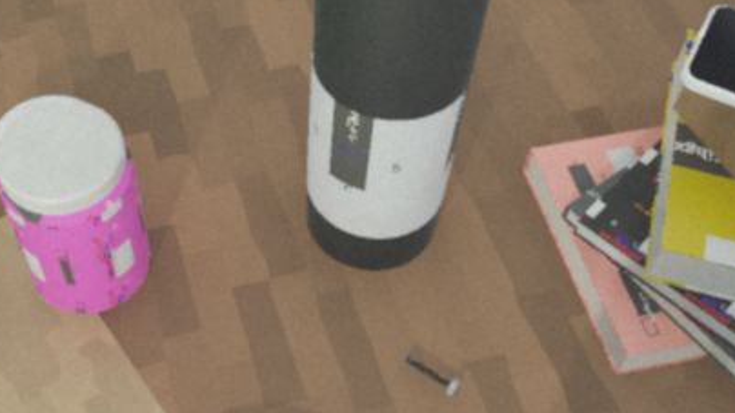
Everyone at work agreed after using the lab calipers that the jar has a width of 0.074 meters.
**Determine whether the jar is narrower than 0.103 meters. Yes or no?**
Yes

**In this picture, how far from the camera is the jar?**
Around 0.537 meters

